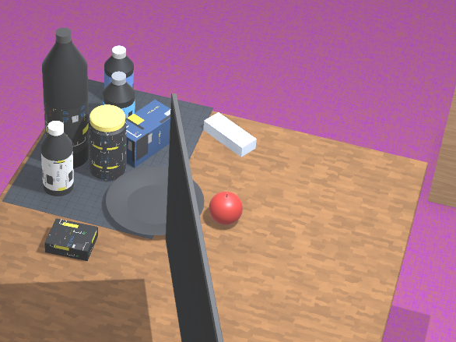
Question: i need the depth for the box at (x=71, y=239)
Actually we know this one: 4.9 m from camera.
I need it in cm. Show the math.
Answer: Distance from the camera = 490.0 cm (as stated)
There's nothing to calculate: the depth is 490.0 cm.
